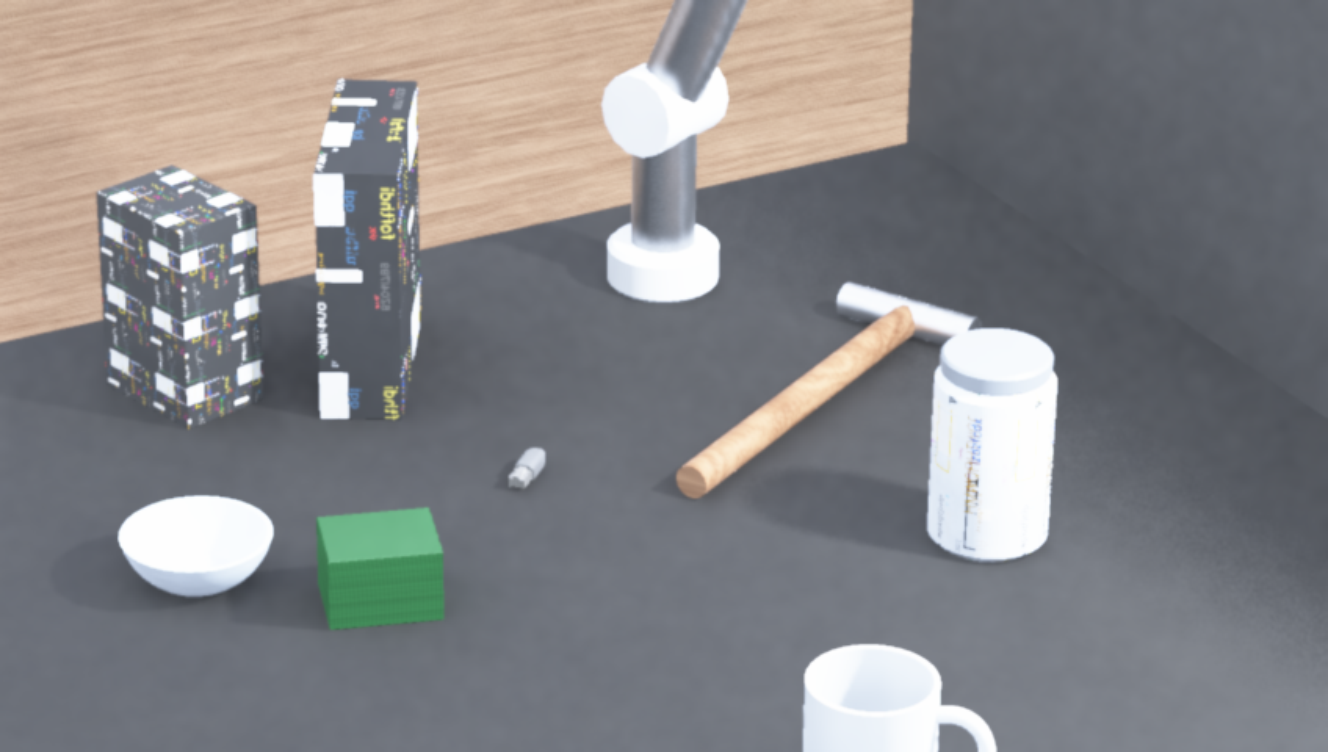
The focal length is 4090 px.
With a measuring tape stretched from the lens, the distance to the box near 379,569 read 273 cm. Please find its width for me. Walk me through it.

Depth = 273.0 cm (as stated)
Endpoints: (319, 574), (442, 563)
Apparent span = √((442 - 319)² + (574 - 563)²) = 123 px
Actual span = depth · apparent span / focal length = 273.0 · 123 / 4090 = 8.2 cm
